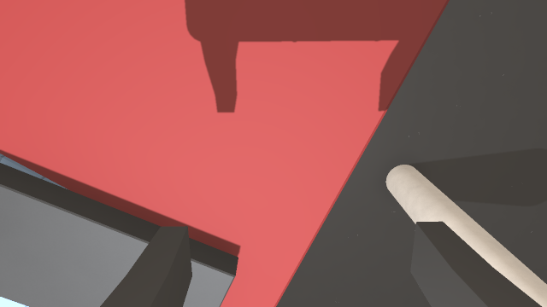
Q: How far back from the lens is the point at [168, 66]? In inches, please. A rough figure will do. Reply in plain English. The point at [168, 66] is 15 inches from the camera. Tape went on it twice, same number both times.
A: The point at [168, 66] has a depth from the camera of 15 inches.
